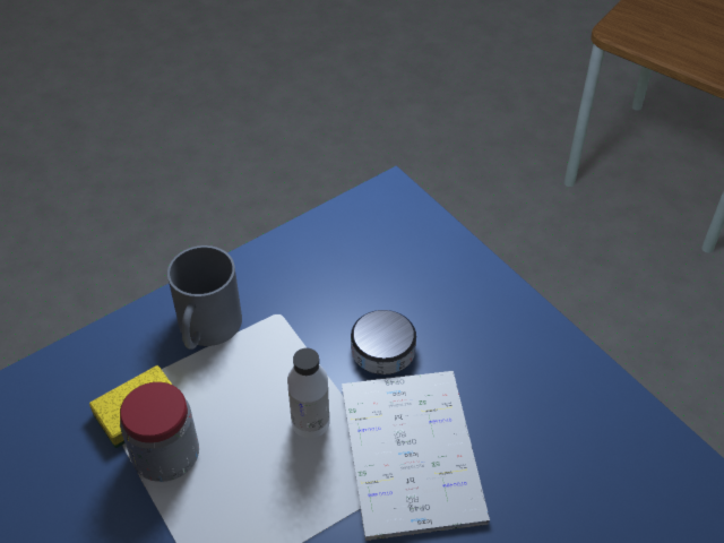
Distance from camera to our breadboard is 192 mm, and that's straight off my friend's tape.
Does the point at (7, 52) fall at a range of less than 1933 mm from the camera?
Nope

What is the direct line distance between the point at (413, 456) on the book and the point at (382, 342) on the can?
158 mm

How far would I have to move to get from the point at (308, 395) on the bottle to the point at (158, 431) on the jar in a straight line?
172 mm

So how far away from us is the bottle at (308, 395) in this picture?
1139 mm

